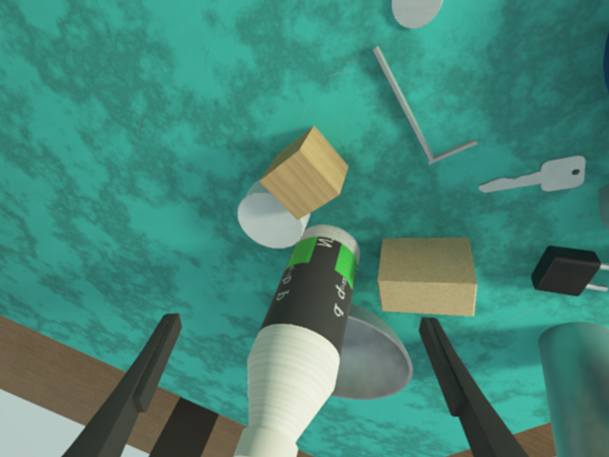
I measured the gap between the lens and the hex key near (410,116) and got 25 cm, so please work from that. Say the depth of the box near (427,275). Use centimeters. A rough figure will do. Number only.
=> 28
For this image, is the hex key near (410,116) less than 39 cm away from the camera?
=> yes
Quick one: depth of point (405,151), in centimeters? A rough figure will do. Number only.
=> 27
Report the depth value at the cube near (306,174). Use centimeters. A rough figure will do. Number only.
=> 26
